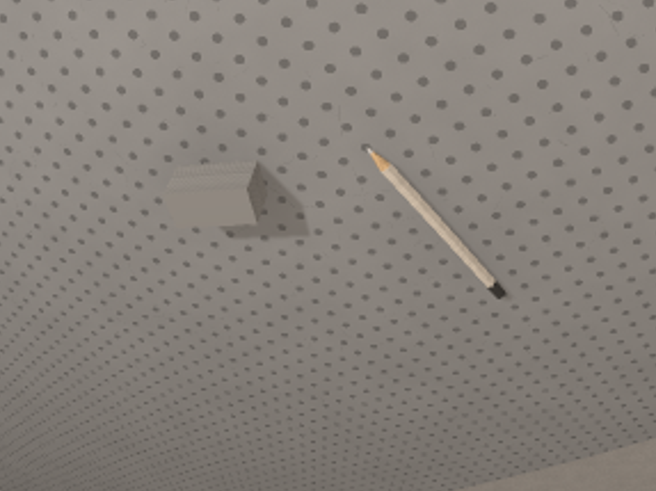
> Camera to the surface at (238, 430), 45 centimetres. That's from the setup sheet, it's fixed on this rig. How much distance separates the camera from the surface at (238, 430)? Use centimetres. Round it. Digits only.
45
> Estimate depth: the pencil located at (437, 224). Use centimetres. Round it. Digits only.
26
